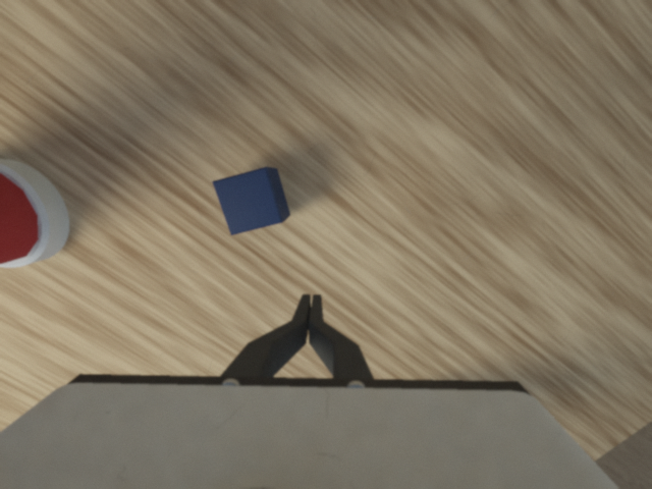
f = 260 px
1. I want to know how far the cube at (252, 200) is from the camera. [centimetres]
18.3
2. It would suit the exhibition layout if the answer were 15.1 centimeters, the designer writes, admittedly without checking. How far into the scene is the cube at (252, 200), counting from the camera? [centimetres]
18.3
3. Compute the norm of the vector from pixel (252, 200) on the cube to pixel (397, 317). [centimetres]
17
